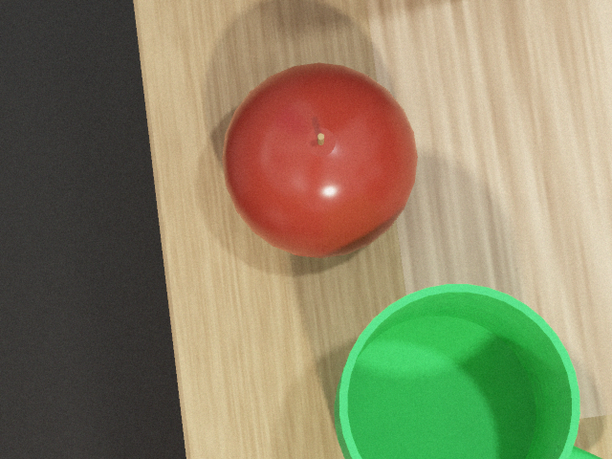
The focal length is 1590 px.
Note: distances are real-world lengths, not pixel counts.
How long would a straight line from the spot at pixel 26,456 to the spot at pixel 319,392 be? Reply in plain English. It's about 722 millimeters.
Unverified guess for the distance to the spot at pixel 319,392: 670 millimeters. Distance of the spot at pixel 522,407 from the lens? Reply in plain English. I'd say 670 millimeters.
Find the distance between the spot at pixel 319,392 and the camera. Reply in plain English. Approximately 676 millimeters.
